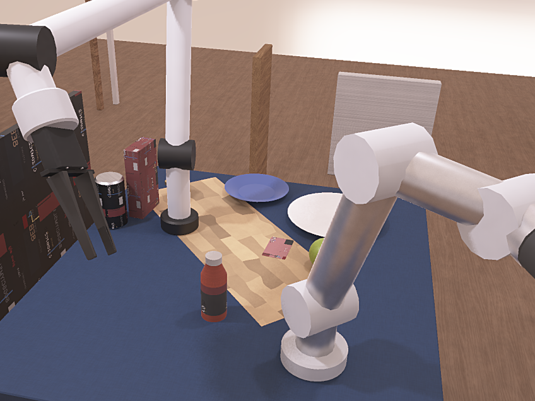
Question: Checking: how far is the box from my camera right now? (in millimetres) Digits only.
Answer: 1345

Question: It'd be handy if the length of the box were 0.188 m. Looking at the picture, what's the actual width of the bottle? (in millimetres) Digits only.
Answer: 47

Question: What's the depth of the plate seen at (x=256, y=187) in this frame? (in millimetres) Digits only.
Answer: 1560

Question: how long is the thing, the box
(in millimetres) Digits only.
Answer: 189

